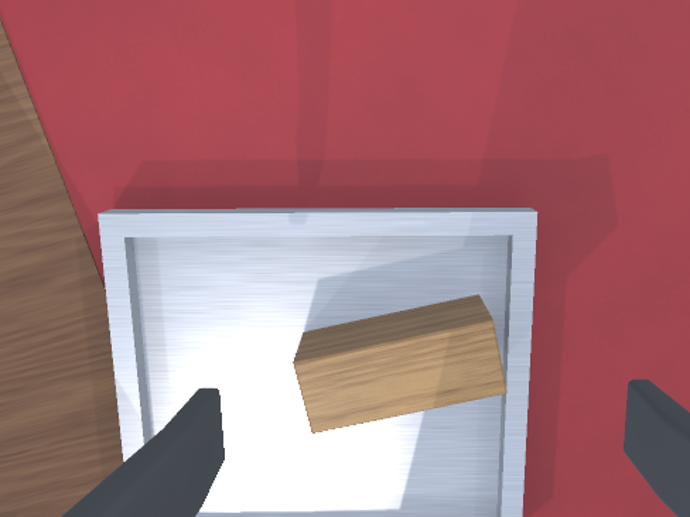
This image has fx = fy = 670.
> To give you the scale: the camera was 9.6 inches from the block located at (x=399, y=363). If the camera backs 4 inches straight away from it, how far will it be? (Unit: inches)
13.6
